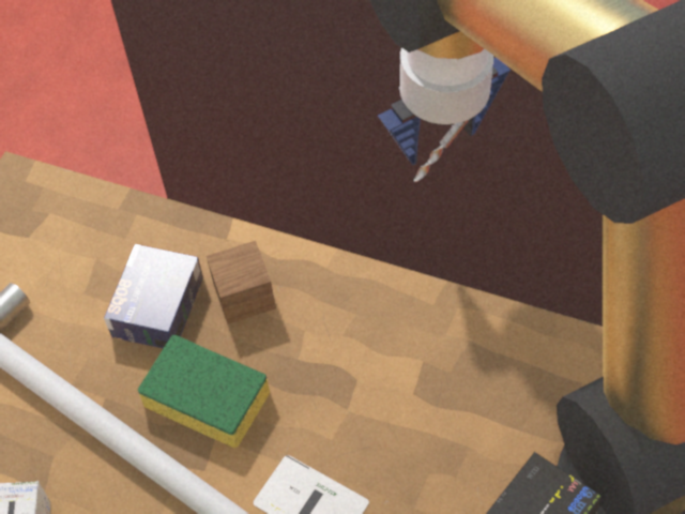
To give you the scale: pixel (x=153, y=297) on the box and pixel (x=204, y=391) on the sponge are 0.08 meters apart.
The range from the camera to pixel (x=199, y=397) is 0.868 meters.
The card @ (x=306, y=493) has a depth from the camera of 0.853 meters.
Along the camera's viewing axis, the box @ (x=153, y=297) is 0.908 meters out.
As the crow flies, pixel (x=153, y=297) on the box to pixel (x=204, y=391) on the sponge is 0.08 meters.
